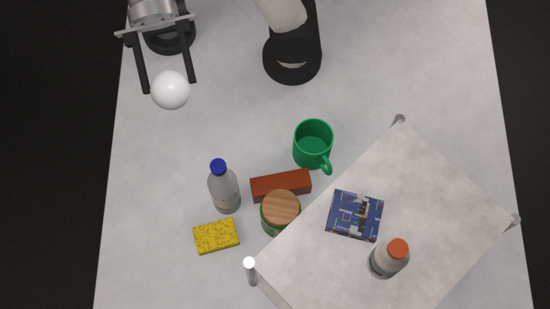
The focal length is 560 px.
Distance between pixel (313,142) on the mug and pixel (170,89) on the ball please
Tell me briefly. 47cm
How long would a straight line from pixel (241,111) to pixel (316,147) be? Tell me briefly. Roughly 19.7cm in a straight line.
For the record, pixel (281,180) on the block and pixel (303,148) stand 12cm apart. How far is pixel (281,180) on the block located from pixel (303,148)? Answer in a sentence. I get 12cm.
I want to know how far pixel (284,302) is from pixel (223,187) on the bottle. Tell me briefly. Straight line: 27.7cm.
